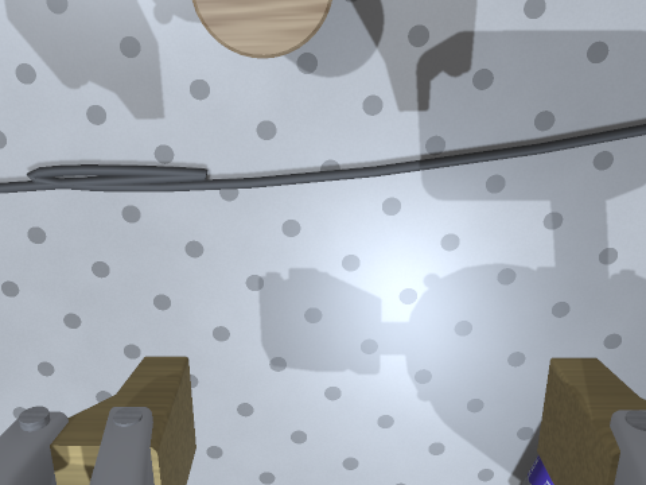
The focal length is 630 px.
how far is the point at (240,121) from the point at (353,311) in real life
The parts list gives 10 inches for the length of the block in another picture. ~3 inches
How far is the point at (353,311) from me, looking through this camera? ~8.7 inches
